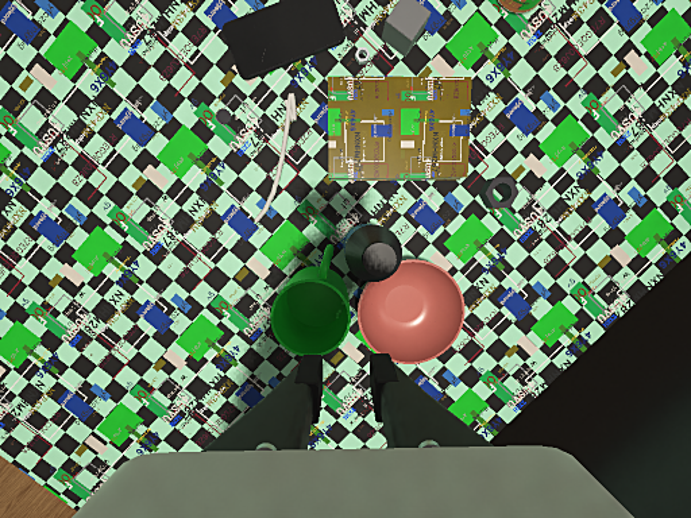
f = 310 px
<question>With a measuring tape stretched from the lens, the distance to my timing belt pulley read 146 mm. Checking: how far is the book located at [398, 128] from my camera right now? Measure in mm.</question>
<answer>388</answer>
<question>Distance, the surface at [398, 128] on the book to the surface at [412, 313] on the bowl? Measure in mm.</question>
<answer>245</answer>
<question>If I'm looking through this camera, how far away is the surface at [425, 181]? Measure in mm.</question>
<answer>423</answer>
